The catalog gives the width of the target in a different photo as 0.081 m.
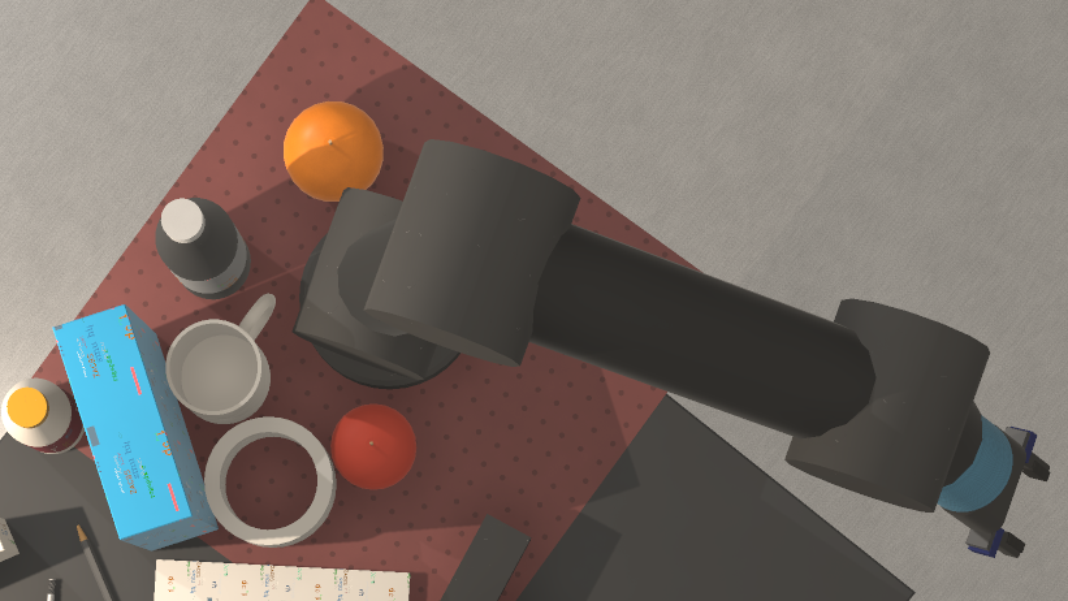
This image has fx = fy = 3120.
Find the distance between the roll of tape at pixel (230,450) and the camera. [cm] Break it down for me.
Actual size ≈ 10.2 cm
Edge pixels: (223, 436), (316, 529)
Size in pixels = √((316 - 223)² + (529 - 436)²) = 132 px
Distance = focal length × actual size / size in pixels = 3120 × 10.2 / 132 = 241.1 cm
